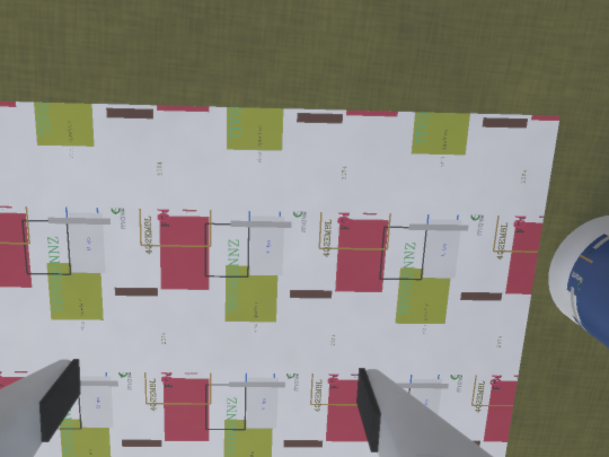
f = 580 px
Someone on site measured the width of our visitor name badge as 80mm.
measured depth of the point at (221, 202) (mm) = 234
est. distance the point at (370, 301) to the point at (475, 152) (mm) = 75
